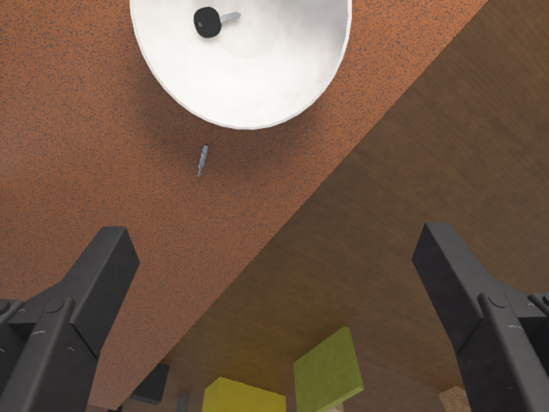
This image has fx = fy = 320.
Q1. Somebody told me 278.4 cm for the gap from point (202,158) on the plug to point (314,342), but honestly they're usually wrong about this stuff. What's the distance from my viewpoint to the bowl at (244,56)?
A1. Approx. 33.4 cm.

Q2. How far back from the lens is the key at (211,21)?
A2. Approx. 30.9 cm.

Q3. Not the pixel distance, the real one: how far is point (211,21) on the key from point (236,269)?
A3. Approx. 36.1 cm.

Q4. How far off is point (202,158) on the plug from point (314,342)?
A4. Approx. 202.3 cm.

